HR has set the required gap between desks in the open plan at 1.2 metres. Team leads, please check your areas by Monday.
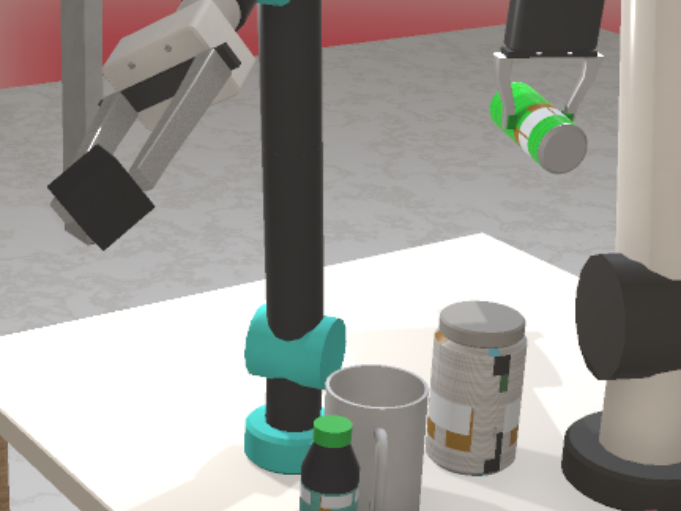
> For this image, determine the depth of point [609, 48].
Close to 6.93 metres.
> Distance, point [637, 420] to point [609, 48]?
approx 5.72 metres
